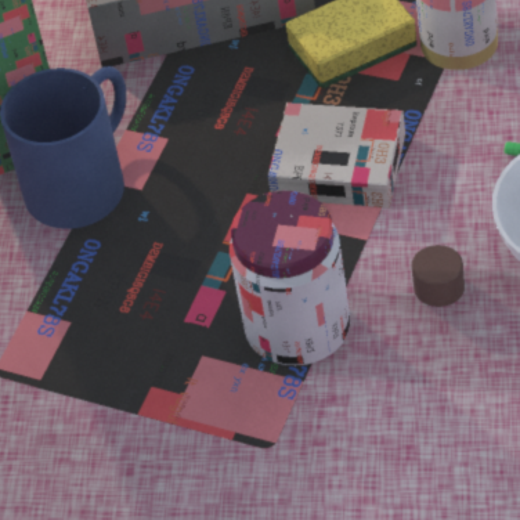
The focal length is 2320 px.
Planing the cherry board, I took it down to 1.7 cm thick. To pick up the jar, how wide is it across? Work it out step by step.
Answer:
Depth ≈ 161.1 cm
Edges: (237, 287), (342, 268)
Size in the image = √((342 − 237)² + (287 − 268)²) = 107 px
Actual size = depth × size in the image ÷ focal length = 161.1 × 107 ÷ 2320 = 7.4 cm
